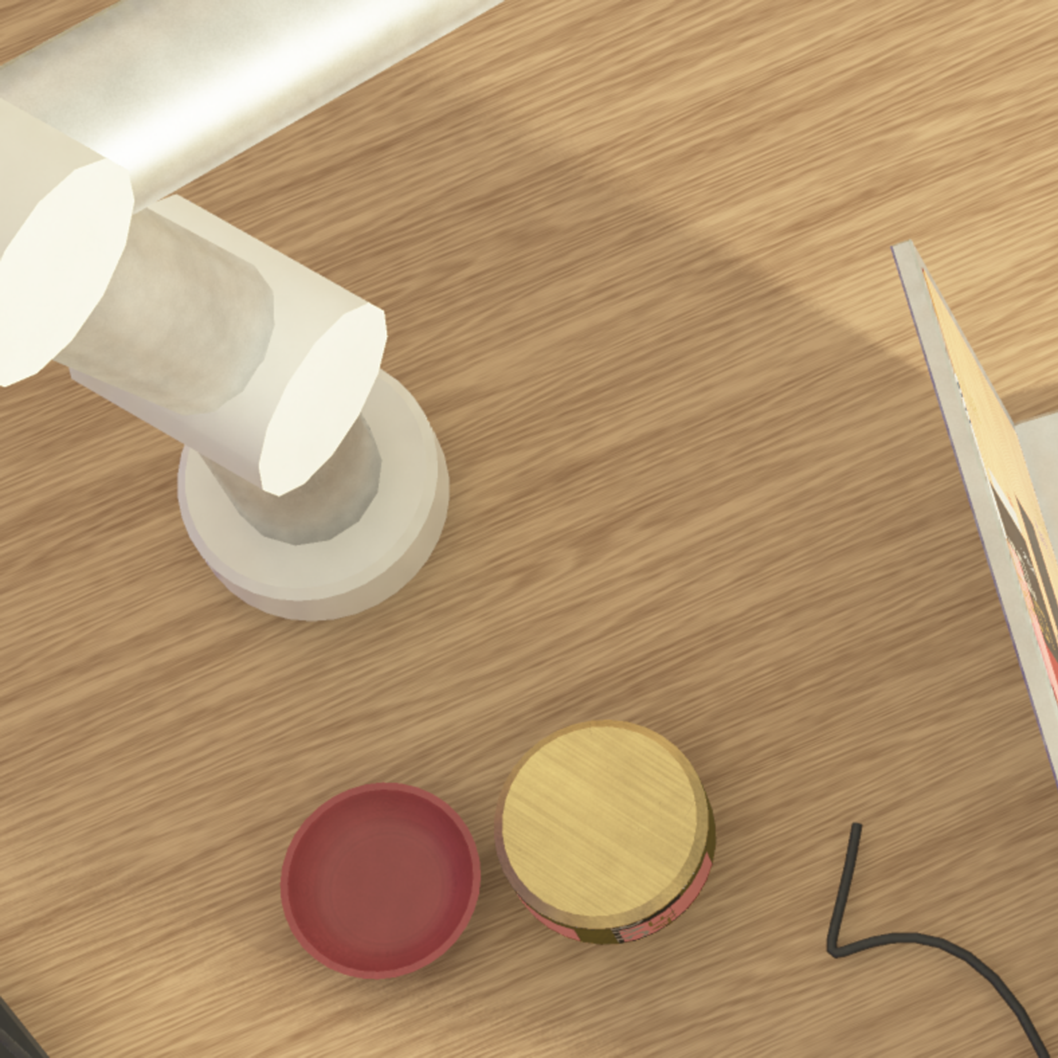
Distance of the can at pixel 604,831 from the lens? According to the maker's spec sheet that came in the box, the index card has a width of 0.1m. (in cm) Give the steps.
Real size ≈ 8.4 cm
Edge pixels: (512, 887), (697, 777)
Size in pixels = √((697 − 512)² + (887 − 777)²) = 215 px
Focal length ≈ 4630 px
Depth = focal length × real size ÷ size in pixels = 4630 × 8.4 ÷ 215 = 180.9 cm
